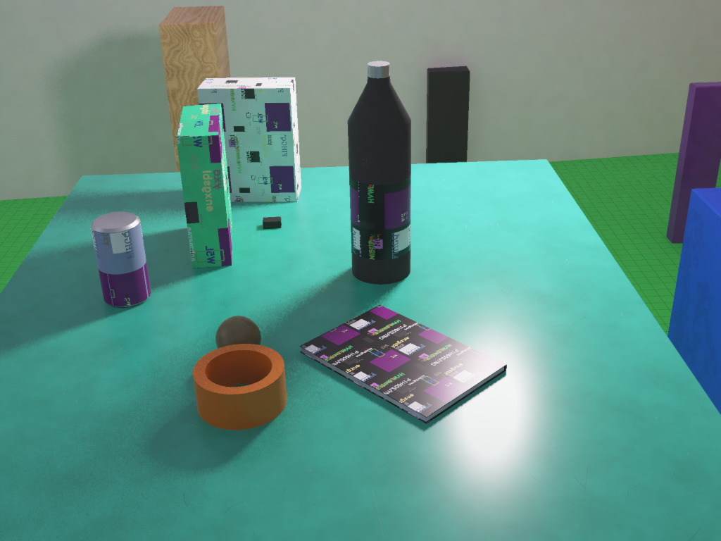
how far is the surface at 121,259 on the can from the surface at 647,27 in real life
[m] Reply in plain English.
They're about 3.382 metres apart.
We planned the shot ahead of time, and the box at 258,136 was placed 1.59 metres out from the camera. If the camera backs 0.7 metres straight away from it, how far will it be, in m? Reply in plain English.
That comes to 2.29 metres.
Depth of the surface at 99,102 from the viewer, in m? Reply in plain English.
3.995 metres.
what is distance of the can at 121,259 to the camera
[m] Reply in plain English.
The depth is 1.252 metres.
